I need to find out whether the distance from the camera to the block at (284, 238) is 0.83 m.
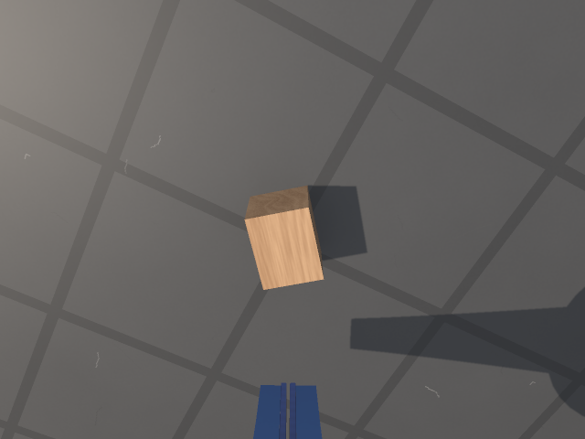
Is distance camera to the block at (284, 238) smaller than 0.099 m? no
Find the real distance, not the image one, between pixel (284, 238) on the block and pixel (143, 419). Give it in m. 0.101
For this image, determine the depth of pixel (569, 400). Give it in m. 0.18
